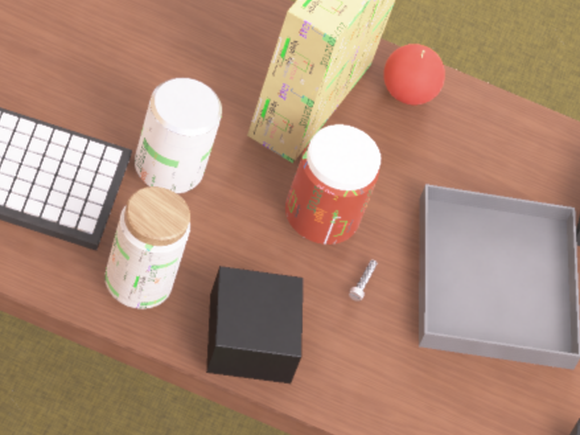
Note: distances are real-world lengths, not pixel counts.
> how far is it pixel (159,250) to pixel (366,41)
0.38 m
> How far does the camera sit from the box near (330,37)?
2.46 m
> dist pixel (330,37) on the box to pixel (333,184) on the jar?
0.15 m
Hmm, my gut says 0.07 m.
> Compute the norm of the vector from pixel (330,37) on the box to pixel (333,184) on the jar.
0.15 m
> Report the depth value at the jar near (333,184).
2.49 m
